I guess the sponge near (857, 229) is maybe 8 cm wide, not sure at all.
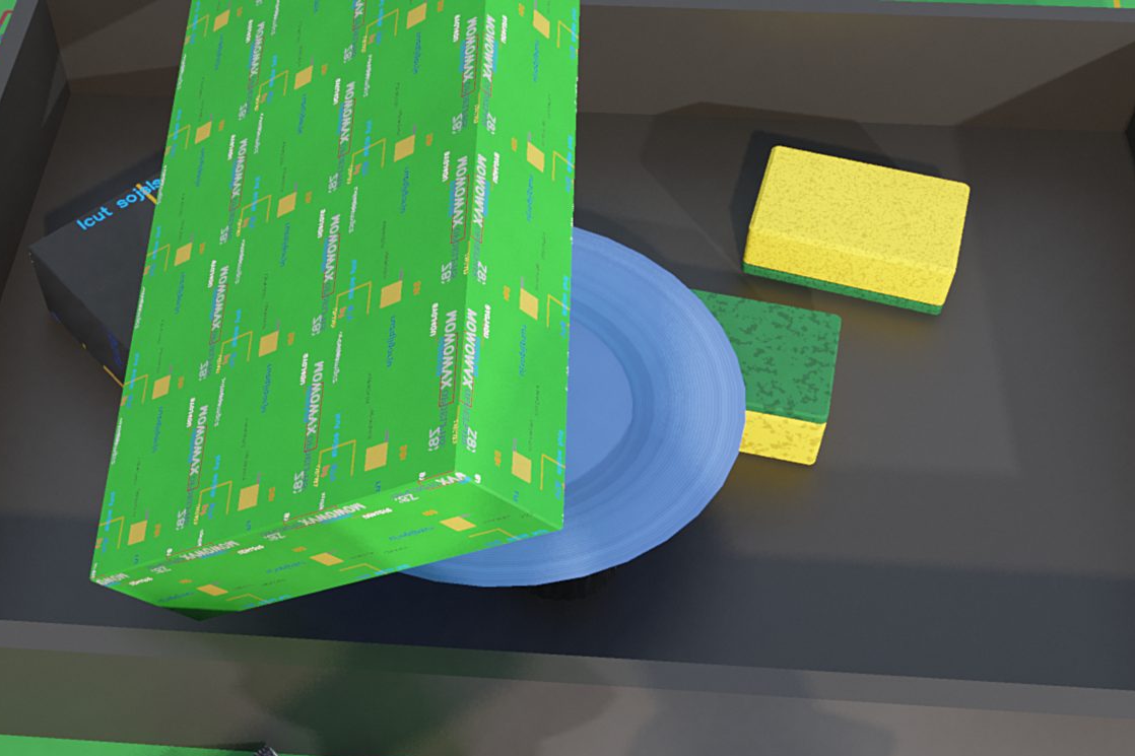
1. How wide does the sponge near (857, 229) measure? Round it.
Width-wise, the sponge near (857, 229) comes in at 7 cm.
